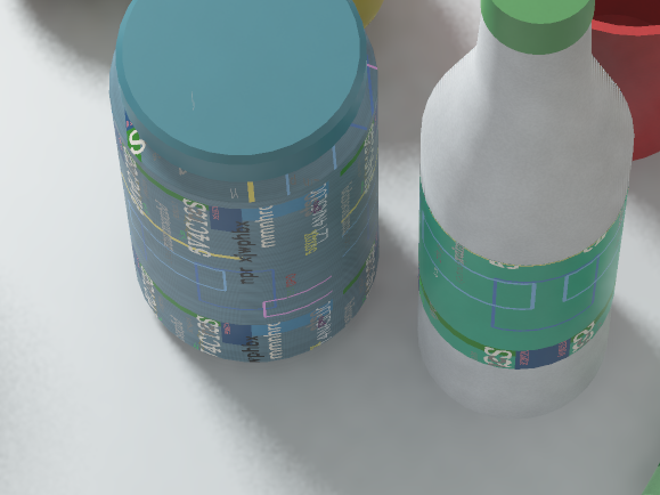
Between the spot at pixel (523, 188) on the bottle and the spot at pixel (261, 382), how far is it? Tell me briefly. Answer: Looks like 17.2 cm.
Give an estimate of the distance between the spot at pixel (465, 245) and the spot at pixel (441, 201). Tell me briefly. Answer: Around 1.8 cm, point to point.
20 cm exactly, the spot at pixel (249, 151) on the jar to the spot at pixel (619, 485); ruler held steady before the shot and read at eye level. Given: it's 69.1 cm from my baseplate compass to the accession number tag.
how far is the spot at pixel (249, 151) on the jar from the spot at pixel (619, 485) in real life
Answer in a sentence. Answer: I get 20 cm.
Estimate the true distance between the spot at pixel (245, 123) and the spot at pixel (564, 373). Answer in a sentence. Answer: It comes to 16.2 cm.
